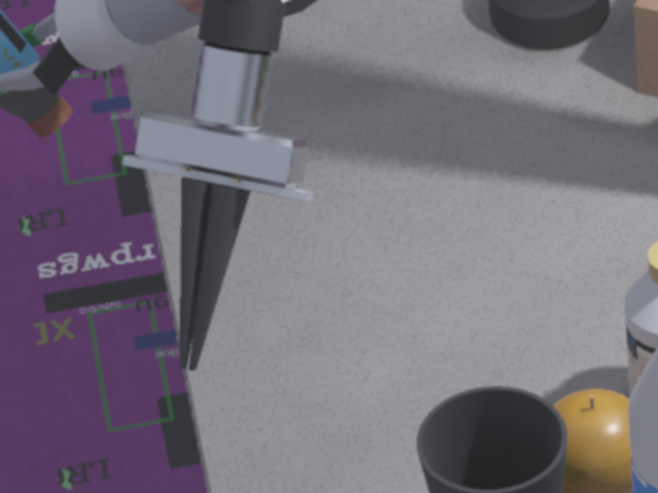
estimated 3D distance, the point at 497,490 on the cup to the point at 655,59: 0.5 m
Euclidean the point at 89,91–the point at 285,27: 1.16 m
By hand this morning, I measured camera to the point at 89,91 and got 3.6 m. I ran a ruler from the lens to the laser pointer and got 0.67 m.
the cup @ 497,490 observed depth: 2.08 m
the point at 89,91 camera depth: 3.6 m
